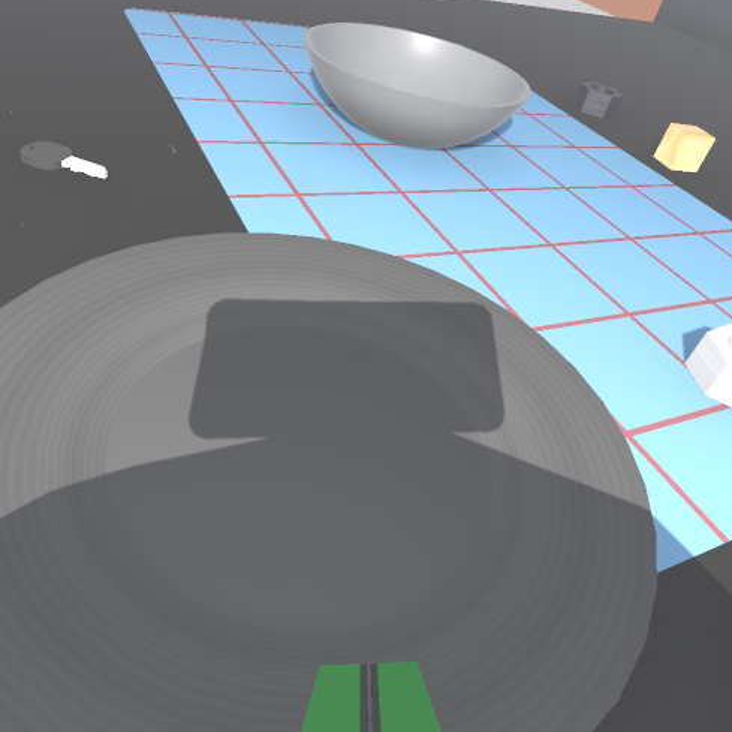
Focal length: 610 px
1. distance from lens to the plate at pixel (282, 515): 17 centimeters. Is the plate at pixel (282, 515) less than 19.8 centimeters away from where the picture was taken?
yes
